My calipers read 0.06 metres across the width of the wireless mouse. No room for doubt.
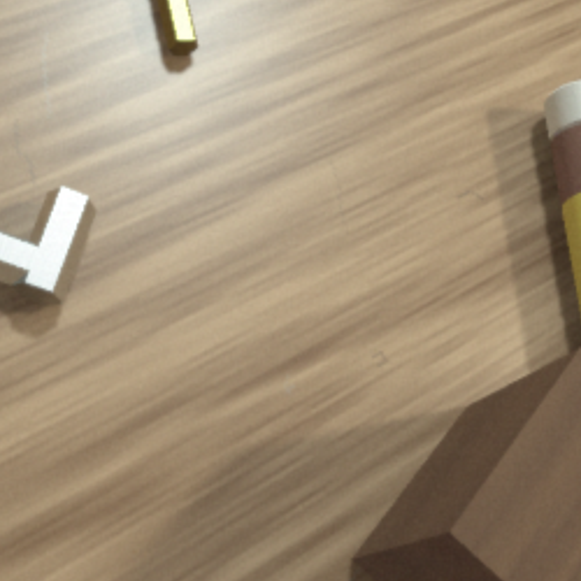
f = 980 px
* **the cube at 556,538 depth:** 0.14 metres.
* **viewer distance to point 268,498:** 0.17 metres.
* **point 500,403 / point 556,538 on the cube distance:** 0.03 metres.
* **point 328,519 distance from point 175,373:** 0.04 metres.
